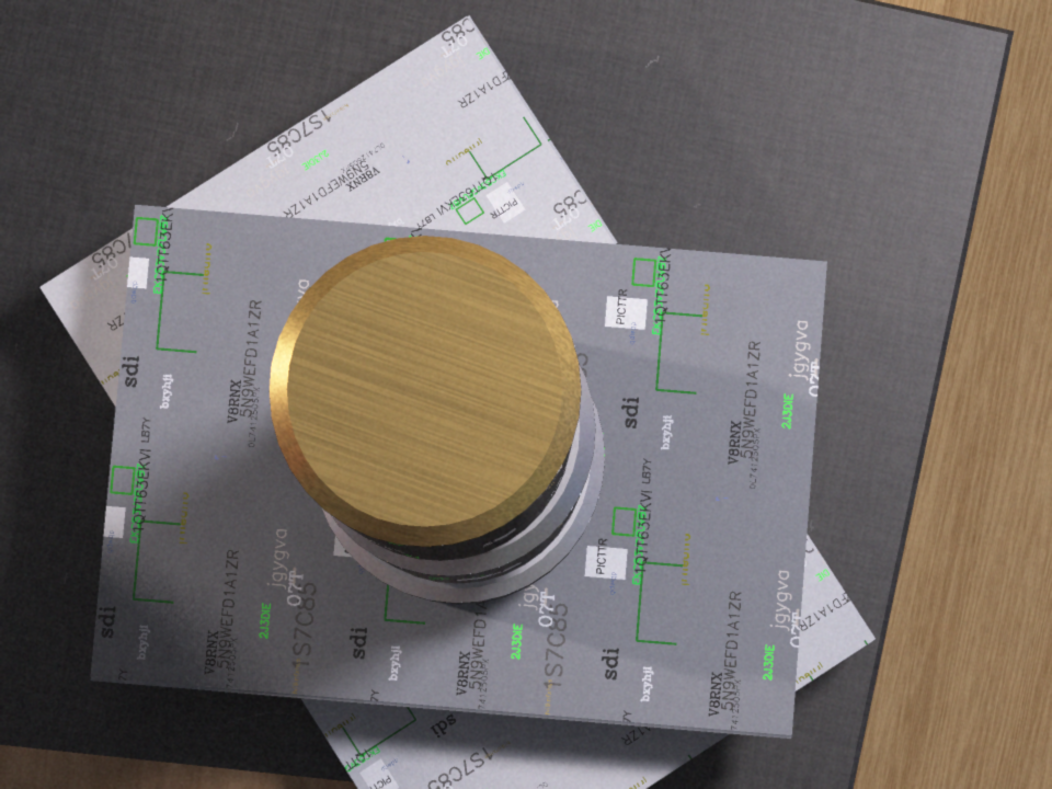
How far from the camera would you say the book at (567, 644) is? 0.88 metres
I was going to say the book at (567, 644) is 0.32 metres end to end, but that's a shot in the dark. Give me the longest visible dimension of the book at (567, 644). 0.21 metres
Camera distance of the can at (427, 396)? 0.62 metres
